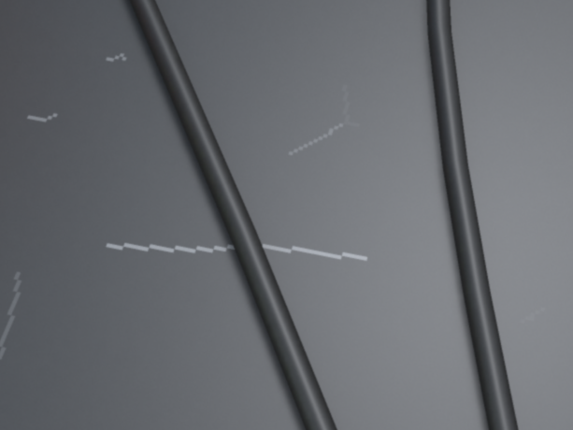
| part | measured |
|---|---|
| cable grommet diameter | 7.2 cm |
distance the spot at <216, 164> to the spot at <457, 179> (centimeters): 3.8
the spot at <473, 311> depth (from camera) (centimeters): 20.1
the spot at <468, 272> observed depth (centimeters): 20.4
